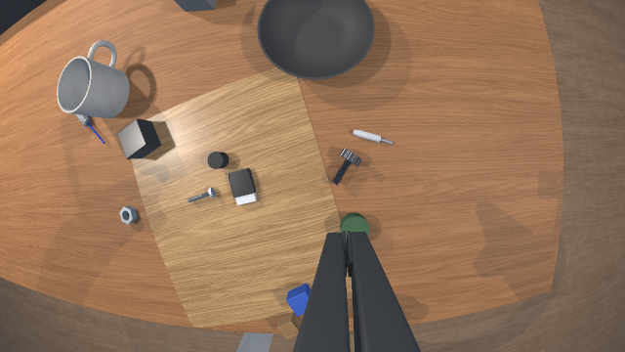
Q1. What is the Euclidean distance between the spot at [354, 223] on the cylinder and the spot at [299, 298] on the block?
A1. 0.13m

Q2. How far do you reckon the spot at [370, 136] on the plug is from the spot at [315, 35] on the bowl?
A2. 0.161m

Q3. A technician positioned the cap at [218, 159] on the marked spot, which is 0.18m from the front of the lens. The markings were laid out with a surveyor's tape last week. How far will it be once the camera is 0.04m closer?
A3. 0.14m

